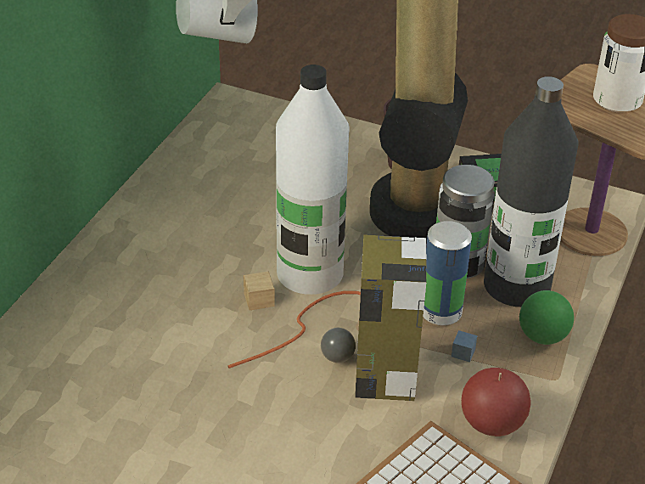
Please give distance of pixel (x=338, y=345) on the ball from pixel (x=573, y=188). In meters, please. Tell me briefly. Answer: Around 0.5 m.
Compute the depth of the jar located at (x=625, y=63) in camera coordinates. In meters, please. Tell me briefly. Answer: Estimated at 1.51 m.
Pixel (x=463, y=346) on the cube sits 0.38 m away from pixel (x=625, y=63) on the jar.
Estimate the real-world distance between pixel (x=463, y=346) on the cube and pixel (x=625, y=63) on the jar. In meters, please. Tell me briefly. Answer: 0.38 m
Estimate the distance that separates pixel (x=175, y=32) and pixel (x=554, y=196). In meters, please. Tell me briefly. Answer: I get 0.61 m.
